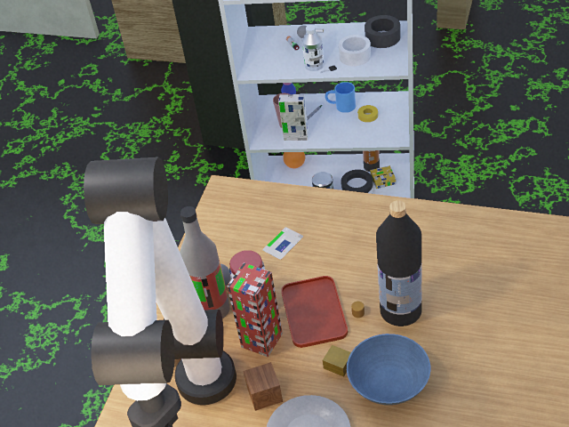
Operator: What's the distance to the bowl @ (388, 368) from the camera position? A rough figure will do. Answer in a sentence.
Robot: Seen from the camera, the bowl @ (388, 368) lies at a depth of 6 ft.
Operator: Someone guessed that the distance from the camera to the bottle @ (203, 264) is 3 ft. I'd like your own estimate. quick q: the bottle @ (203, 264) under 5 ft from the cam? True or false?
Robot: False.
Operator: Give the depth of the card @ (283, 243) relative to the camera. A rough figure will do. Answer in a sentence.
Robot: The distance from the camera to the card @ (283, 243) is 7 ft.
